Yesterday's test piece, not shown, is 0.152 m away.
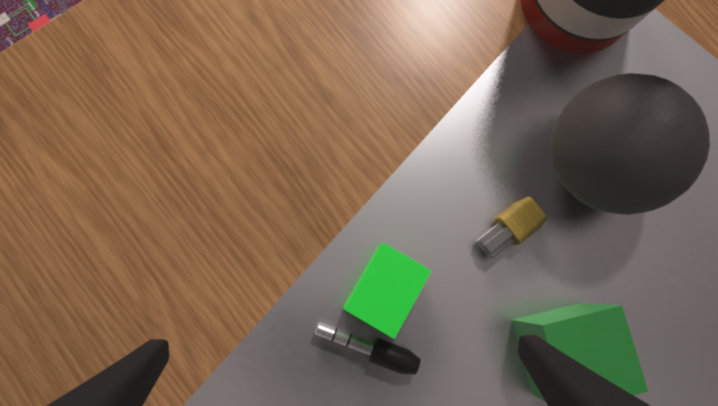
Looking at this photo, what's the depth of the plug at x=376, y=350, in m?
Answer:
It's 0.238 m away.
